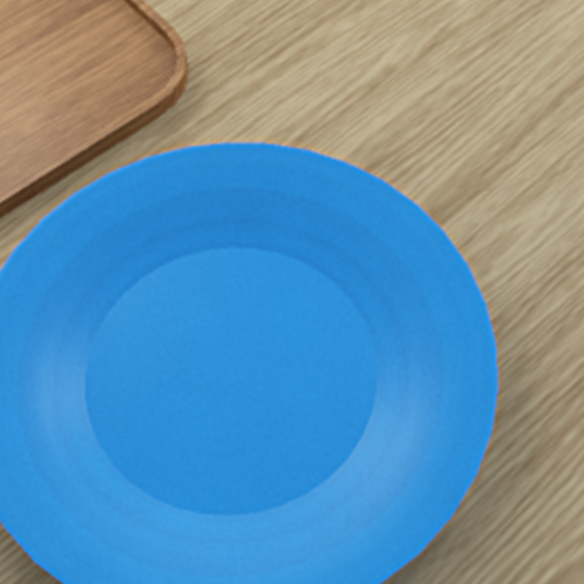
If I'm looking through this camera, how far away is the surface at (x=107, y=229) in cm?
roughly 42.2 centimetres
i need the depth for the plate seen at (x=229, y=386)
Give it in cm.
roughly 39.4 centimetres
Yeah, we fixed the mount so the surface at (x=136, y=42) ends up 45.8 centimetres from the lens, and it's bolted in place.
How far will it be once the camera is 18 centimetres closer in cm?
27.8 centimetres
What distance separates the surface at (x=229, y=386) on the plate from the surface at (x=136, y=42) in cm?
roughly 18.9 centimetres
